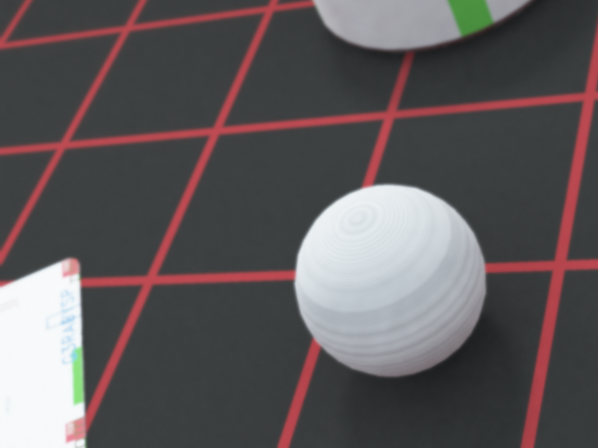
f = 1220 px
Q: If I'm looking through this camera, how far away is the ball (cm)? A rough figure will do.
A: About 25 cm.
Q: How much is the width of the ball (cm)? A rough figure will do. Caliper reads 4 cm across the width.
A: 4 cm wide.
